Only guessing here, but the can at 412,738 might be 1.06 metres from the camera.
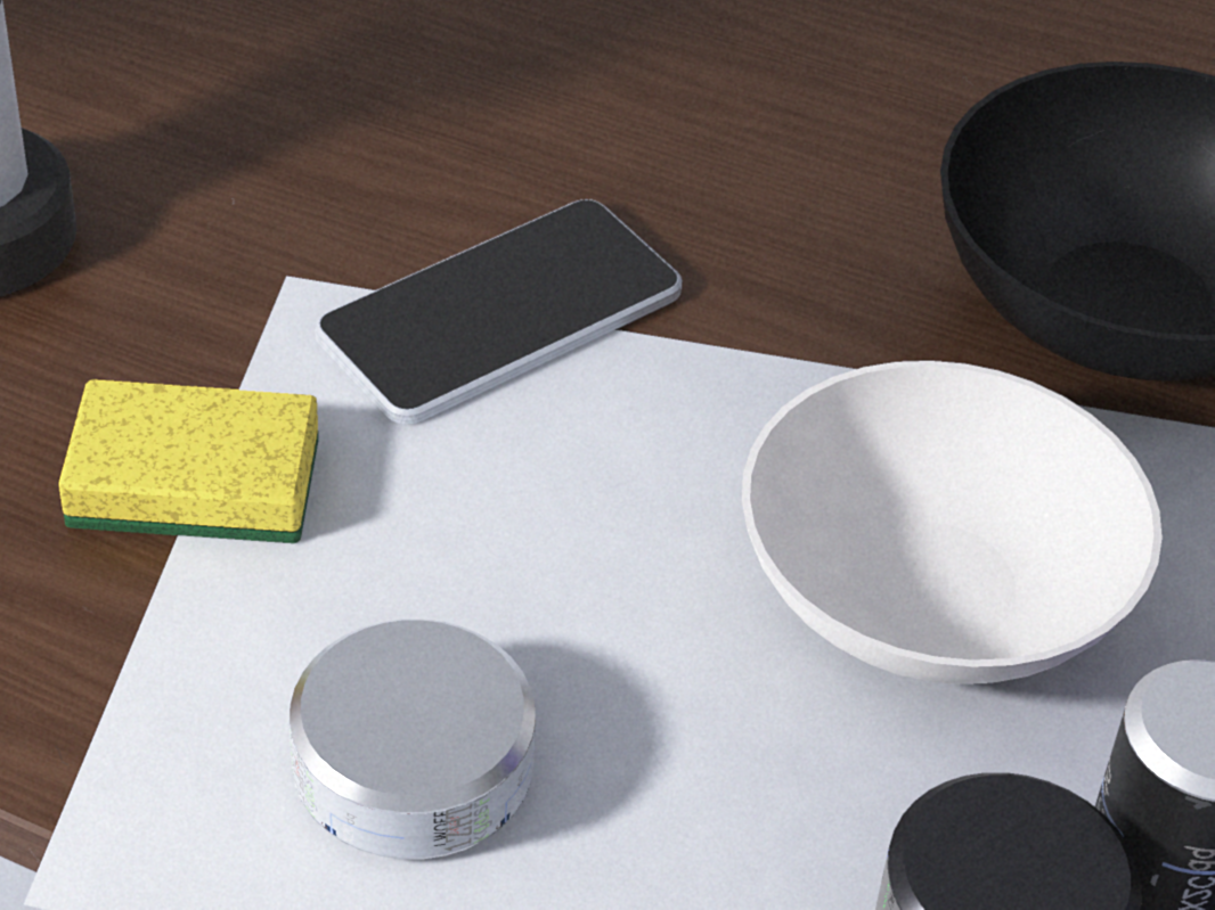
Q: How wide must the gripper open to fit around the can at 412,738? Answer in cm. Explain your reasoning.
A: Distance from the camera ≈ 88.2 cm
Endpoints: (290, 738), (533, 738)
Apparent size = 533 - 290 = 243 px
Focal length ≈ 2580 px
Actual size = distance from the camera * apparent size / focal length = 88.2 * 243 / 2580 = 8.3 cm
